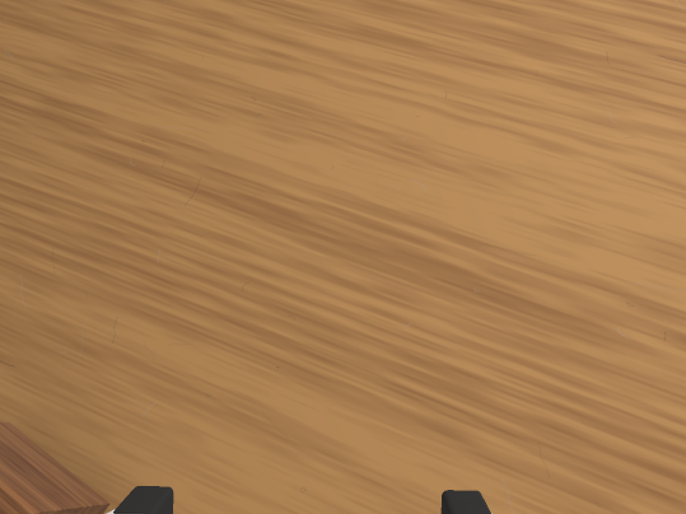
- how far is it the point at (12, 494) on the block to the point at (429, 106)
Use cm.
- 20.4 centimetres
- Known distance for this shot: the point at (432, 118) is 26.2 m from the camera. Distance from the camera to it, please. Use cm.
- It looks closer to 26.2 centimetres, so I'd double-check that 26.2 m.
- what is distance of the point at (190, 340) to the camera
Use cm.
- 25.2 centimetres
